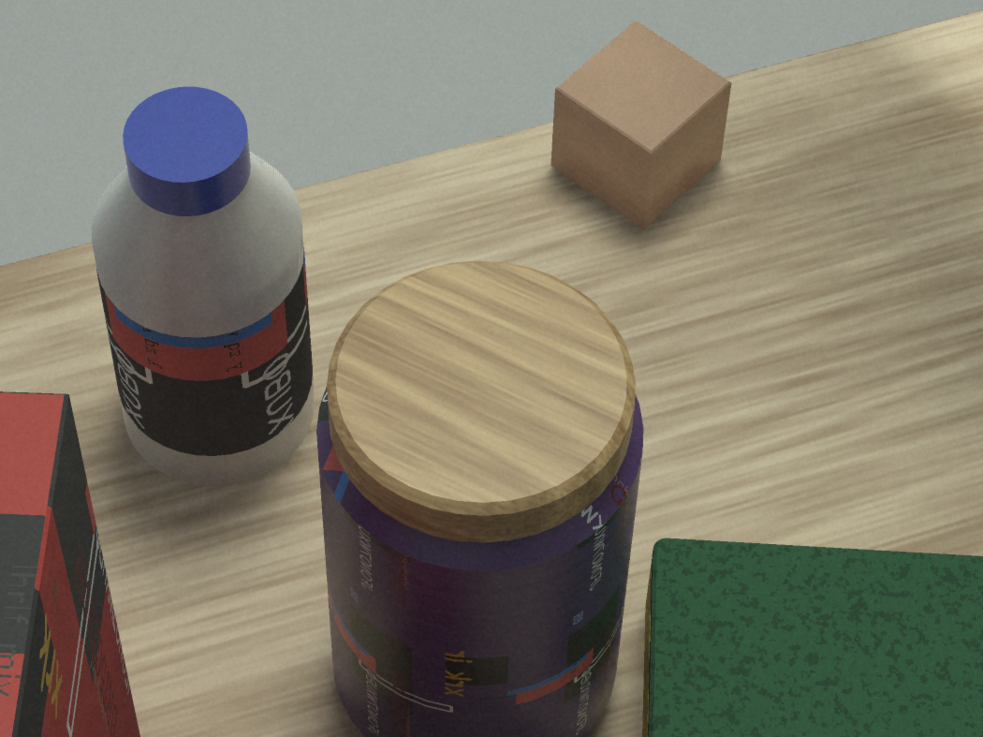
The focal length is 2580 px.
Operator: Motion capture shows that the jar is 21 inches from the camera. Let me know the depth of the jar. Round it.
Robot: 21 inches
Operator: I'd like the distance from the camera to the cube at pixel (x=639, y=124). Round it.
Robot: 28 inches
